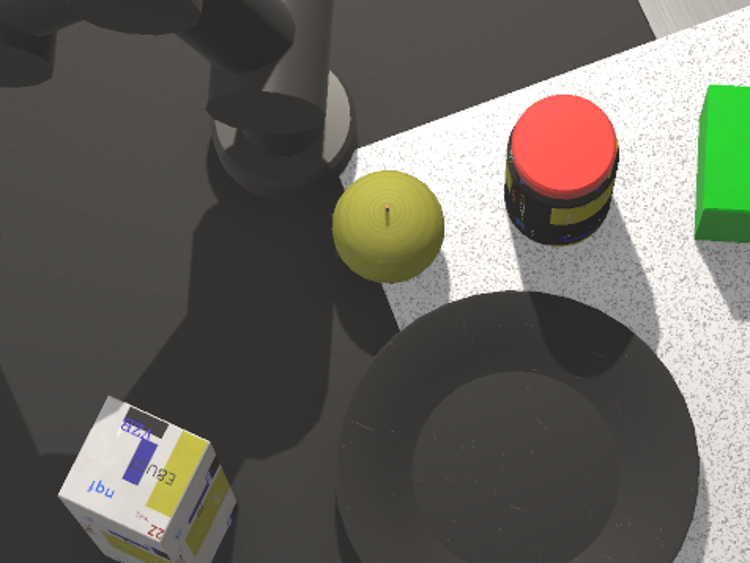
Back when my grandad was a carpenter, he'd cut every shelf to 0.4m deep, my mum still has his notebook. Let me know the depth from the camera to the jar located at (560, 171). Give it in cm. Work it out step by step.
Real size ≈ 7.5 cm
Edge pixels: (507, 166), (615, 174)
Size in the image = √((615 − 507)² + (174 − 166)²) = 108 px
Focal length ≈ 2430 px
Distance = focal length × real size / size in the image = 2430 × 7.5 / 108 = 168.8 cm
